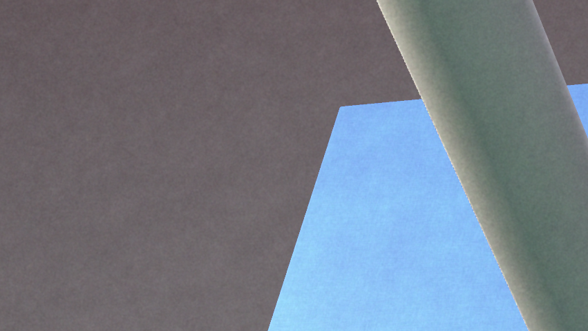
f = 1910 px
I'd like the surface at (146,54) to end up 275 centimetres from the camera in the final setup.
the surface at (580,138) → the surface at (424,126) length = 70 centimetres
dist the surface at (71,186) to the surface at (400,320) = 174 centimetres
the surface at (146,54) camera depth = 320 centimetres
